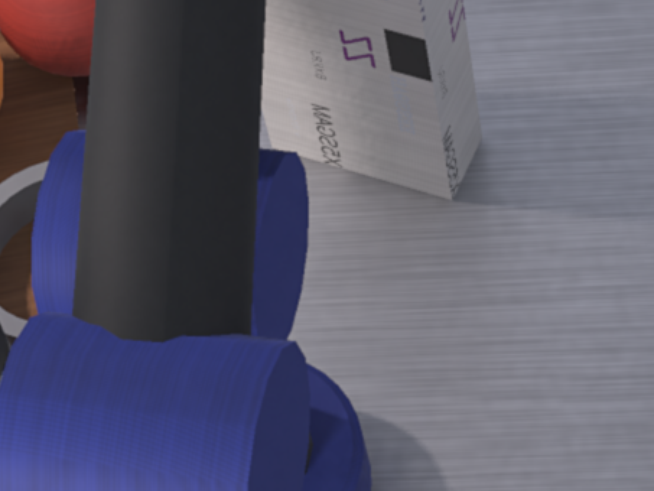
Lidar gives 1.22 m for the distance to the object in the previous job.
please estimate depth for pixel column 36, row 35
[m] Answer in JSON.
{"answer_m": 1.15}
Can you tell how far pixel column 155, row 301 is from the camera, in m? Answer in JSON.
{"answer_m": 0.78}
